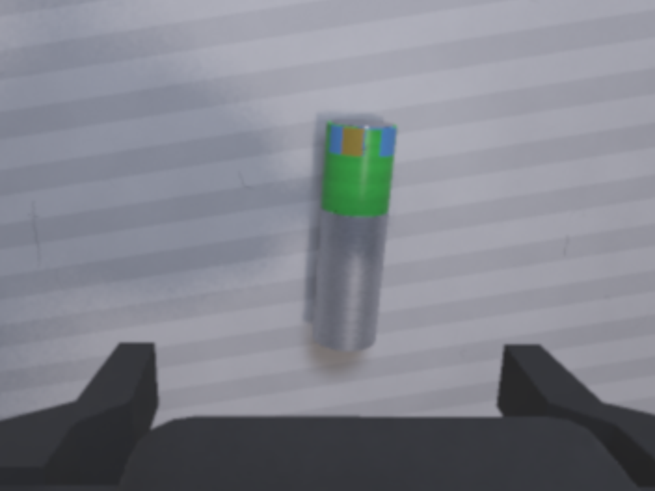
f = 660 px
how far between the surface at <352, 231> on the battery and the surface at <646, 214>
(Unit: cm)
That's roughly 10.4 centimetres.
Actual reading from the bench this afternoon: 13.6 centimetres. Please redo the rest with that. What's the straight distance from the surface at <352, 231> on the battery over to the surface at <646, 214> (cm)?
That's given as 13.6 centimetres.
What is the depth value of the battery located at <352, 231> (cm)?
25.5 centimetres from the camera.
